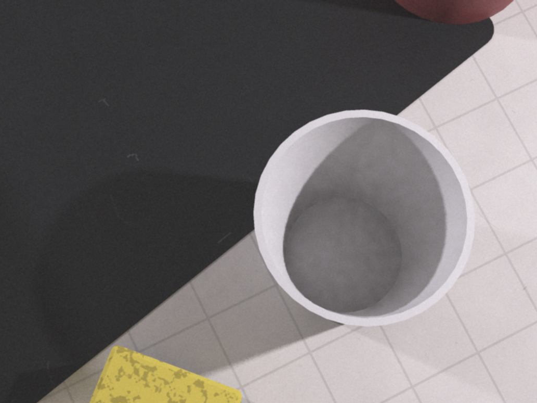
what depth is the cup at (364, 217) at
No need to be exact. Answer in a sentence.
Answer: The z-distance from the camera to the cup at (364, 217) is 44 centimeters.
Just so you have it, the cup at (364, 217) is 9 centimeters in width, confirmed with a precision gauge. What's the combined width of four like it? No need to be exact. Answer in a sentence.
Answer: Going by the figure you gave, it's 36 centimeters.
